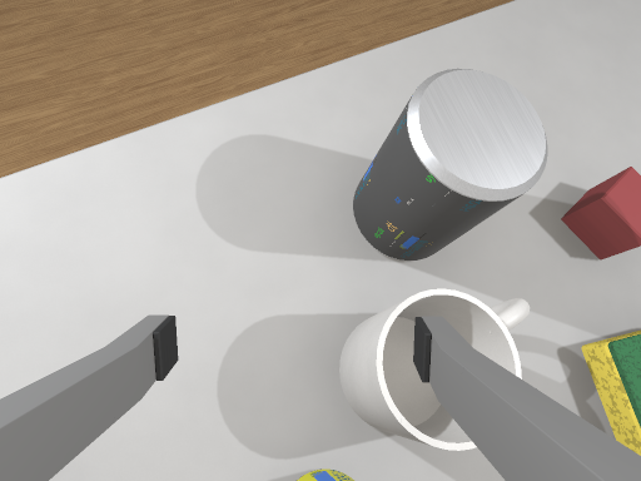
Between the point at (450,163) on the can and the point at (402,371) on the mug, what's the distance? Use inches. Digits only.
5.4
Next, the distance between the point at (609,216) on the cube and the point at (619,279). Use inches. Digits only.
2.3
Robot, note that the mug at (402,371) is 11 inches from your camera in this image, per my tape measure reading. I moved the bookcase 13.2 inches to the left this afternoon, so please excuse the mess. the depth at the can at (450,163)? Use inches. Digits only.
8
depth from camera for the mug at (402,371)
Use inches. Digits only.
11
